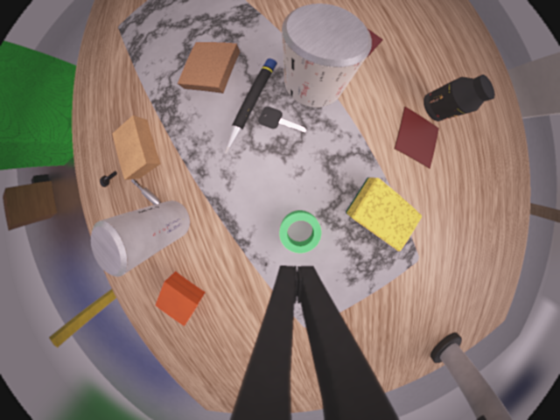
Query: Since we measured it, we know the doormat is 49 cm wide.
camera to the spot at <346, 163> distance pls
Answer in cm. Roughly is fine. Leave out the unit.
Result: 23
